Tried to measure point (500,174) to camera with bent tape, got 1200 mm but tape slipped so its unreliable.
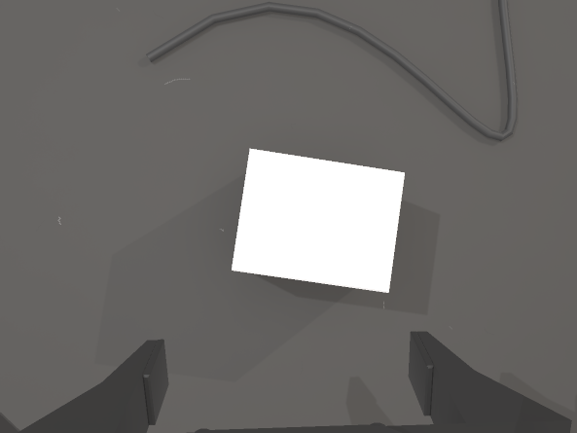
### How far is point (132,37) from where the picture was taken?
The depth is 311 mm.

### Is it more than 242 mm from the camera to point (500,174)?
Yes

